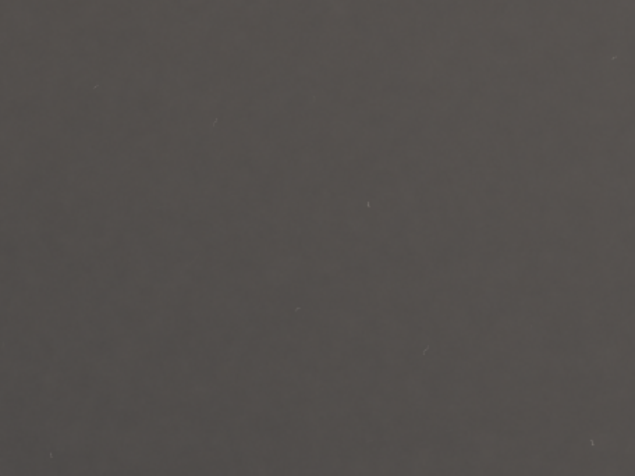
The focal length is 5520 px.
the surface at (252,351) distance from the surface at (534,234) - 46 millimeters
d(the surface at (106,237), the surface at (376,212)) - 45 millimeters
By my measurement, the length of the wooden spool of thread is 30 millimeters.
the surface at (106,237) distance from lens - 851 millimeters
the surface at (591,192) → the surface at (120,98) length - 85 millimeters
